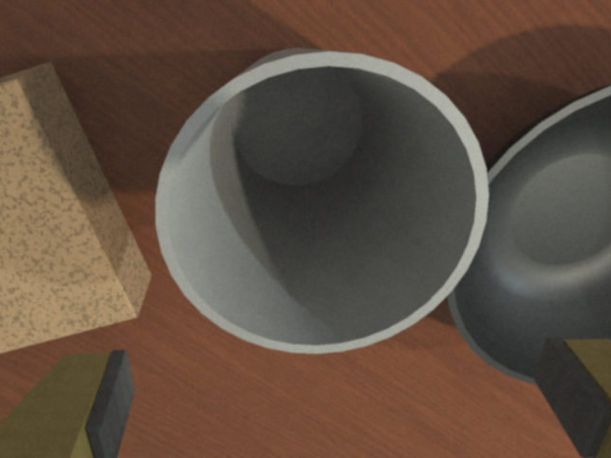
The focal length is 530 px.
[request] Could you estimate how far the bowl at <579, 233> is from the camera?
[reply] 24.5 centimetres
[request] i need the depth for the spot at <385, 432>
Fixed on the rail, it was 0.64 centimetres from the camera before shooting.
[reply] That 0.64 centimetres doesn't fit this picture. I'd estimate 30 centimetres.
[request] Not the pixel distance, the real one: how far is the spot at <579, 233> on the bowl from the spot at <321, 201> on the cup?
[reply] 12.2 centimetres
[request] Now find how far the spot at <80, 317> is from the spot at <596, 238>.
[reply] 22.7 centimetres
